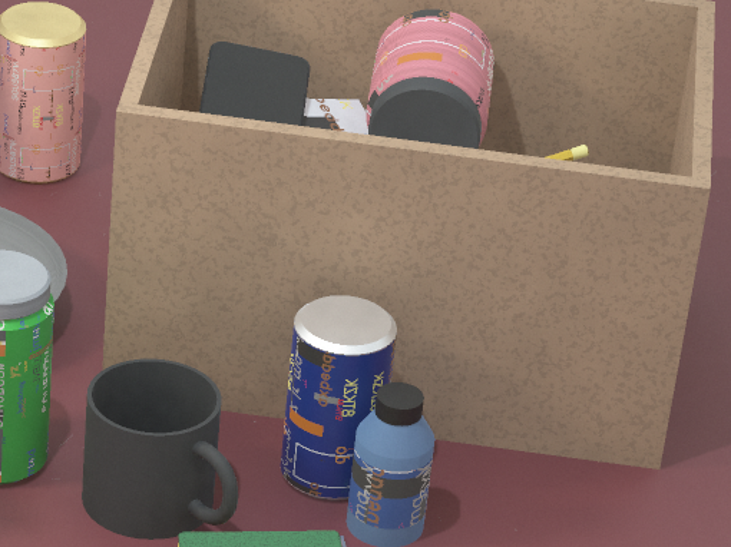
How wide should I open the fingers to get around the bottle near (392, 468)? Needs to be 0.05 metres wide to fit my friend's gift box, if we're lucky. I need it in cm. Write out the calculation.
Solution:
Distance ≈ 199.9 cm
Endpoints: (352, 459), (431, 469)
Apparent span = √((431 - 352)² + (469 - 459)²) = 80 px
Focal length ≈ 3160 px
True span = distance × apparent span / focal length = 199.9 × 80 / 3160 = 5.1 cm
